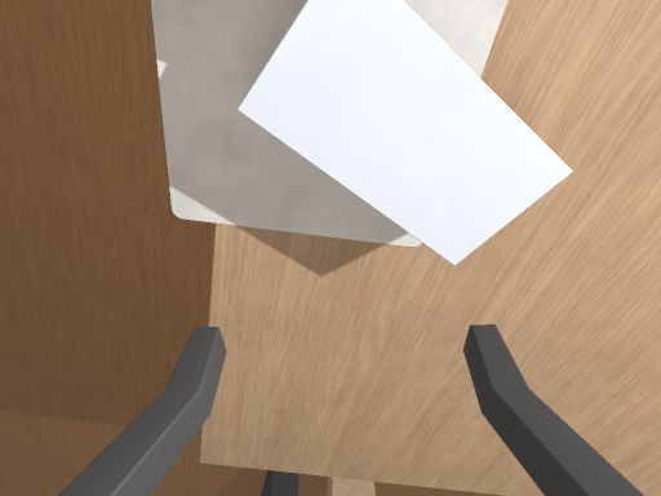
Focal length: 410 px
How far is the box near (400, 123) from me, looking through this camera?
29.9 cm
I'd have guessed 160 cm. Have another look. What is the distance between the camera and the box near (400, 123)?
29.9 cm
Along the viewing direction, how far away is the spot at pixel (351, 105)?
29.1 cm
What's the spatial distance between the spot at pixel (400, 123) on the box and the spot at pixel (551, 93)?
16.9 cm
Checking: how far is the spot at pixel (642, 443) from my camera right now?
73.2 cm
